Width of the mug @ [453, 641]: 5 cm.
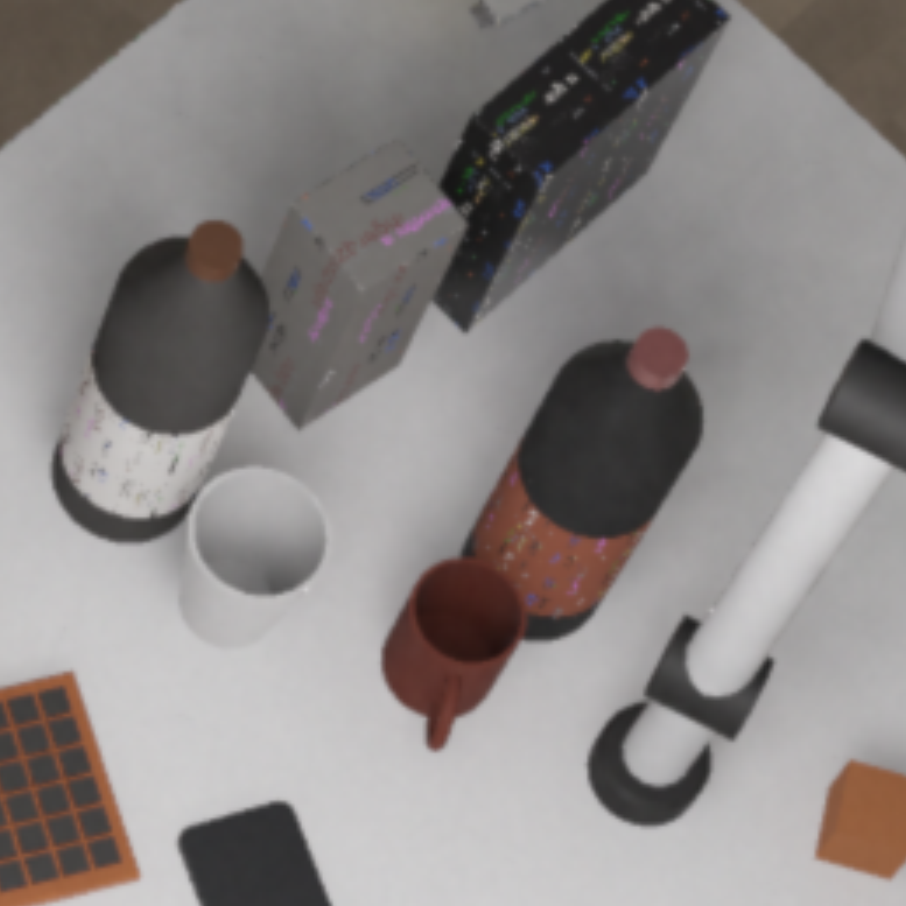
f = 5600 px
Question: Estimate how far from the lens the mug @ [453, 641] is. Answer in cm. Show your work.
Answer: Physical span ≈ 5.0 cm, as given
Edges: (395, 617), (494, 676)
Span in the image = √((494 - 395)² + (676 - 617)²) = 115 px
Distance = focal length · physical span / span in the image = 5600 · 5.0 / 115 = 243.5 cm
